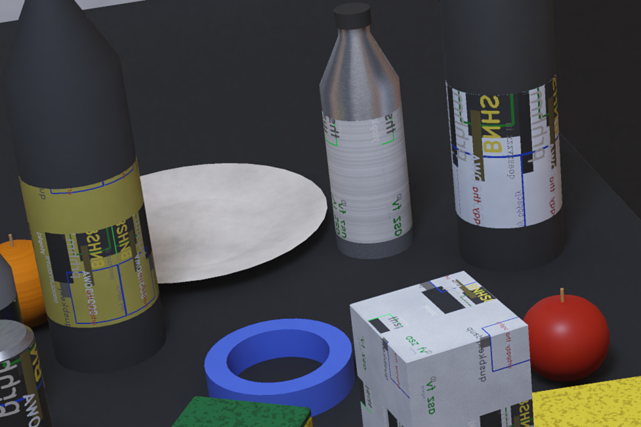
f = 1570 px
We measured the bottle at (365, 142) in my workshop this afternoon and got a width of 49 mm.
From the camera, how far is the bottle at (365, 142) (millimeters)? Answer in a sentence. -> The depth is 977 mm.
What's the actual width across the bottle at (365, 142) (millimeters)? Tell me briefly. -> 49 mm wide.
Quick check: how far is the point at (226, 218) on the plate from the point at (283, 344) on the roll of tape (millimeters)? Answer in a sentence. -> It comes to 196 mm.
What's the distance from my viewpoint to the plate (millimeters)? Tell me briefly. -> Depth: 1082 mm.
